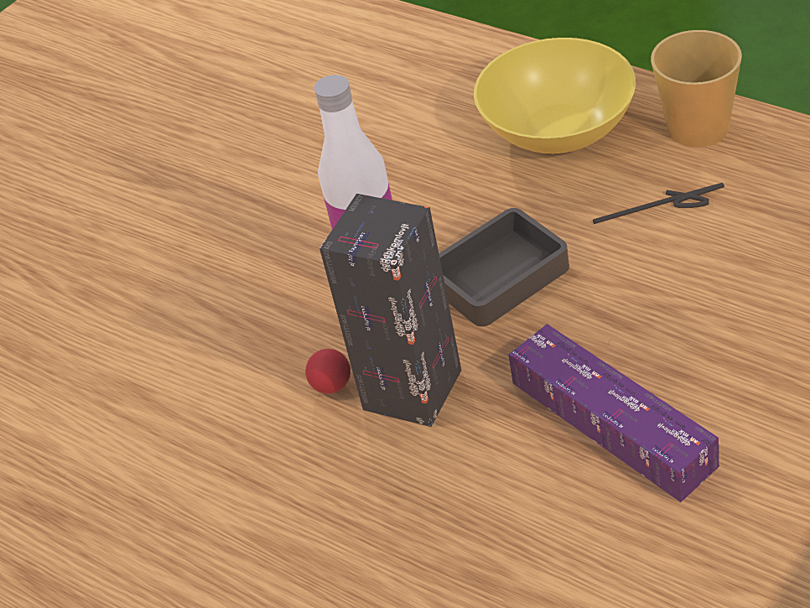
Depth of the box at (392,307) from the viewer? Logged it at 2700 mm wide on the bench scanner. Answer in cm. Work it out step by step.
2700 mm can't be right, so I'll go by the picture.
True size ≈ 9.4 cm
Edge pixels: (338, 320), (447, 299)
Size in the image = √((447 - 338)² + (320 - 299)²) = 111 px
Focal length ≈ 1500 px
Depth = focal length × true size / size in the image = 1500 × 9.4 / 111 = 127.0 cm
